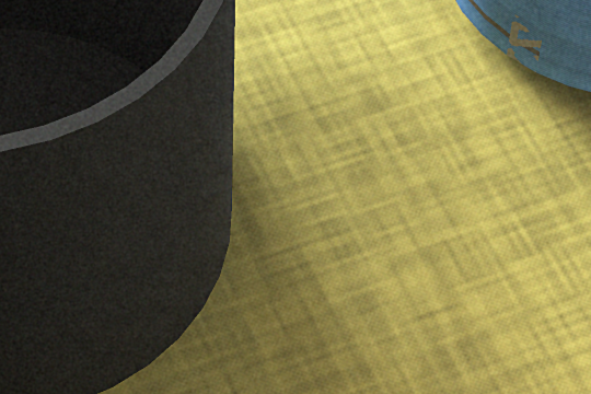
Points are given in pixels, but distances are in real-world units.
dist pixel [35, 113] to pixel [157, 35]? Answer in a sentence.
From pixel [35, 113] to pixel [157, 35] it is 1.1 inches.
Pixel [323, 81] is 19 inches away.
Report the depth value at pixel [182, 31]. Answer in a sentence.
Along the camera's viewing axis, pixel [182, 31] is 17.8 inches out.
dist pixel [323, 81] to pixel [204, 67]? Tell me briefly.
Straight-line distance, pixel [323, 81] to pixel [204, 67]: 3.7 inches.
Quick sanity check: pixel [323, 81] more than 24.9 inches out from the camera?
No
